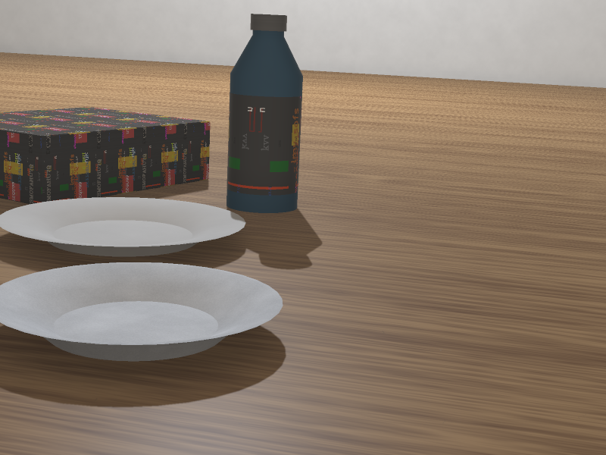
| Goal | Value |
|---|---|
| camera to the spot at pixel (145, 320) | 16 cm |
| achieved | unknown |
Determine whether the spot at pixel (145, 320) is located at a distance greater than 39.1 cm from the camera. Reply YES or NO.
YES
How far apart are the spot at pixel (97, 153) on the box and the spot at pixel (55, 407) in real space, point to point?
46.8 cm
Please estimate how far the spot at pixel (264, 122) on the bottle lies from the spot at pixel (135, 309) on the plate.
31.3 cm
